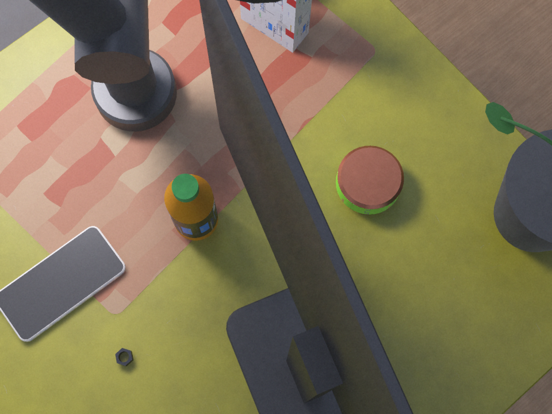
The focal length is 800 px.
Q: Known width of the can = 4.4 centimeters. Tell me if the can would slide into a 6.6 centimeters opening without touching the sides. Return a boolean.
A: true
